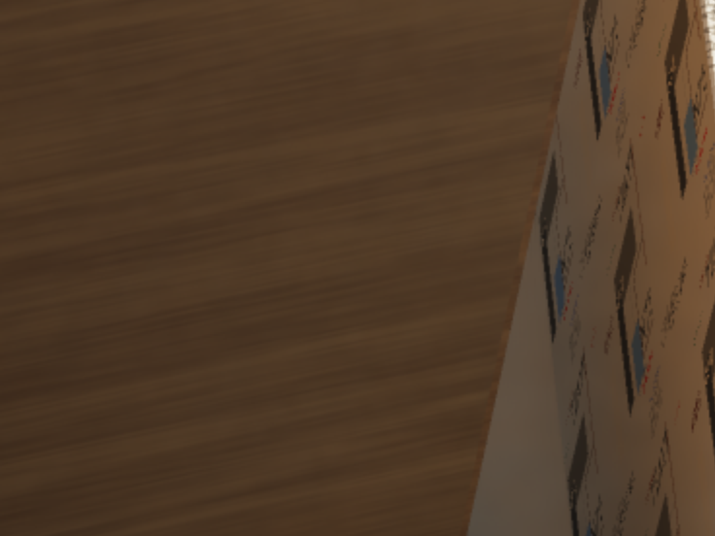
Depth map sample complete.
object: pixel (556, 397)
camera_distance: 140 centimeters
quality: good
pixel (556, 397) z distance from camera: 140 centimeters
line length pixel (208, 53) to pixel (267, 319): 8.1 centimeters
